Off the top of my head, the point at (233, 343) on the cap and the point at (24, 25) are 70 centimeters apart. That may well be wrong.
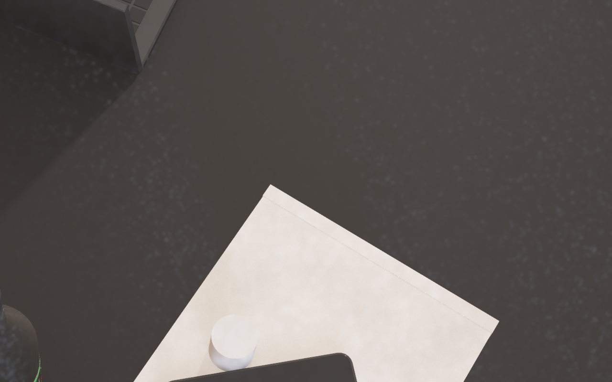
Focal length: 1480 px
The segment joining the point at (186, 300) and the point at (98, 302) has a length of 8.5 centimeters.
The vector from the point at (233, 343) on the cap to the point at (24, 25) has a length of 55.5 centimeters.
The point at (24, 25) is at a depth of 152.9 centimeters.
